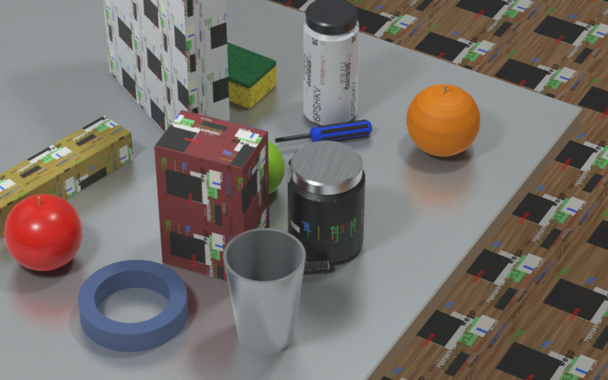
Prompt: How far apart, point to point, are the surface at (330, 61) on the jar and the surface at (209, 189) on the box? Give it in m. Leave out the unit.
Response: 0.28

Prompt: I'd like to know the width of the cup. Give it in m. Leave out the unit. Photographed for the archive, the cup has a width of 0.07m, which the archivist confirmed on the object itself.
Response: 0.07

